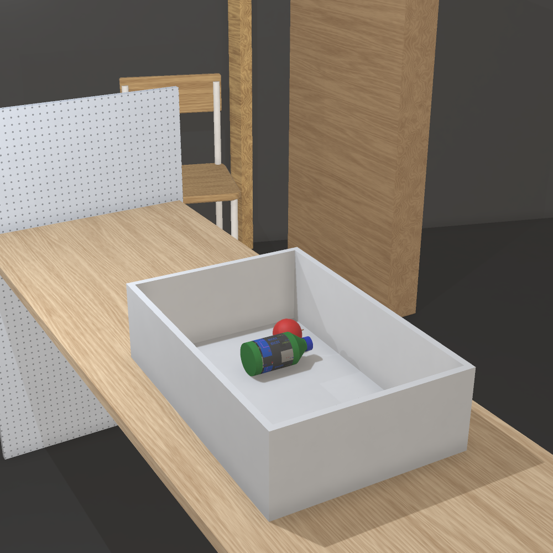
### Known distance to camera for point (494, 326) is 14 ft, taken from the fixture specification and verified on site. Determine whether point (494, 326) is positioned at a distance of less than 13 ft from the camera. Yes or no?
no

